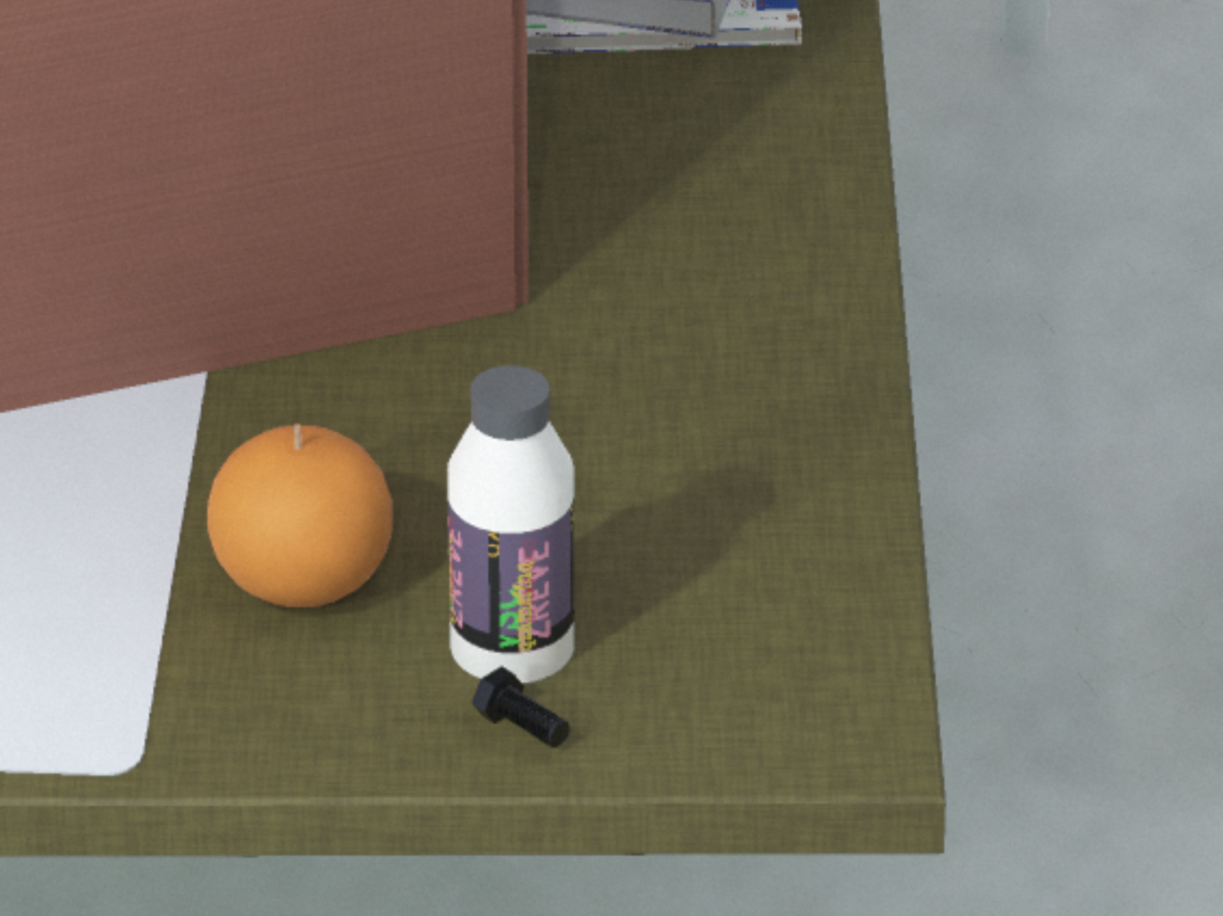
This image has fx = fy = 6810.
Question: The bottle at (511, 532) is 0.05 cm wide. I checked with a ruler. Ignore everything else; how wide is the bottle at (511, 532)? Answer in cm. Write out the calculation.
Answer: 0.05 cm can't be right, so I'll go by the picture.
Distance from the camera ≈ 259.8 cm
Opposite edges: (450, 523), (573, 523)
Apparent size = 573 - 450 = 123 px
Physical size = distance from the camera · apparent size / focal length = 259.8 · 123 / 6810 = 4.7 cm
